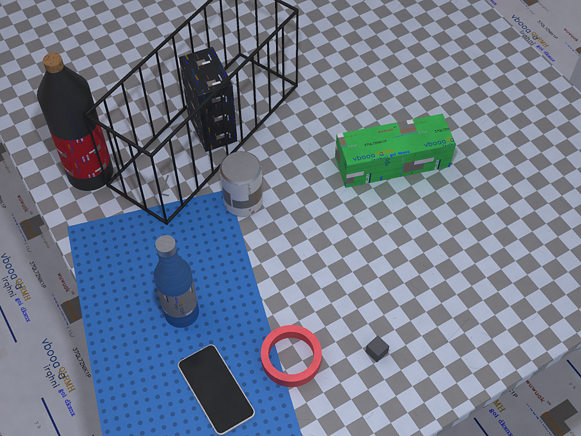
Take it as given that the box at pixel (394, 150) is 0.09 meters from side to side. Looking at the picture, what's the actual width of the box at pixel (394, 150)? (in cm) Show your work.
Physical size ≈ 9.0 cm (given)
There's nothing to calculate: the width is 9.0 cm.
